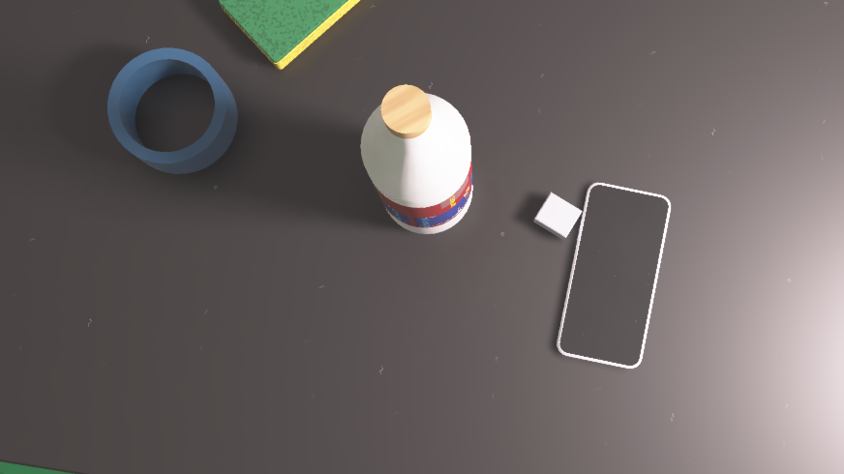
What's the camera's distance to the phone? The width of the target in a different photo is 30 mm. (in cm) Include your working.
True size ≈ 6.9 cm
Endpoints: (572, 267), (655, 283)
Size in the image = √((655 − 572)² + (283 − 267)²) = 85 px
Focal length ≈ 1300 px
Depth = focal length × true size / size in the image = 1300 × 6.9 / 85 = 105.5 cm
